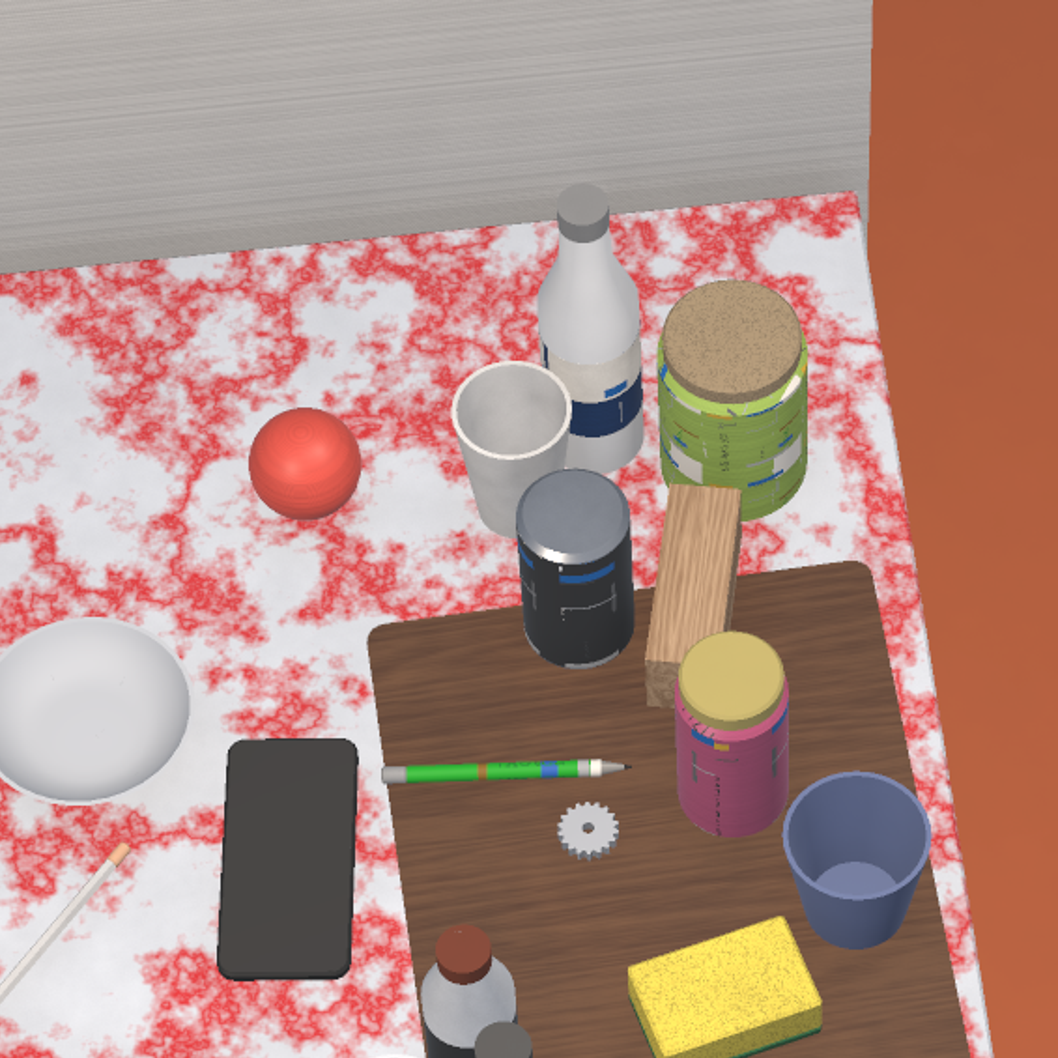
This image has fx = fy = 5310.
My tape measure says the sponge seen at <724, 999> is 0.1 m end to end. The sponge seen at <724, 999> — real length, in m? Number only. 0.1
